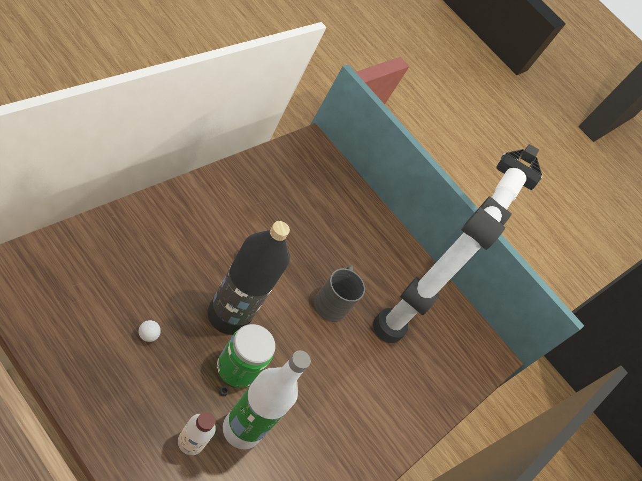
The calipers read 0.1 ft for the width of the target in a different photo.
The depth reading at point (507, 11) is 13 ft.
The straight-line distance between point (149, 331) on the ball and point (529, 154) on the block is 3 ft.
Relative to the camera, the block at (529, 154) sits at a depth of 5 ft.
